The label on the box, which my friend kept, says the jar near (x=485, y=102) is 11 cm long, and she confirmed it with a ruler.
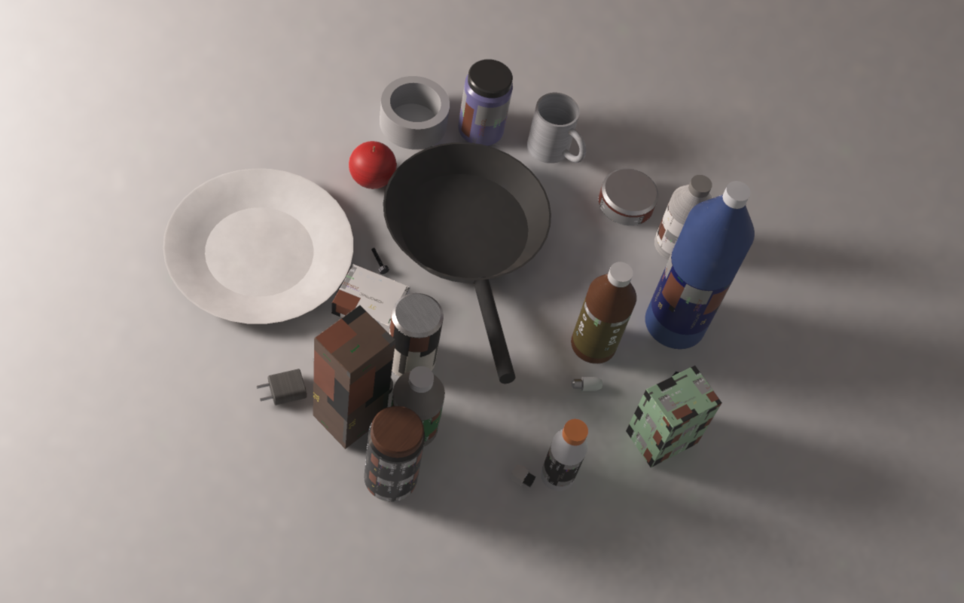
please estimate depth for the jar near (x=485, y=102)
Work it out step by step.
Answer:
True size = 11.0 cm (from the question)
Endpoints: (478, 143), (493, 60)
Apparent size = √((493 - 478)² + (143 - 60)²) = 84 px
Focal length ≈ 1290 px
Distance from the camera = focal length · true size / apparent size = 1290 · 11.0 / 84 = 168.9 cm
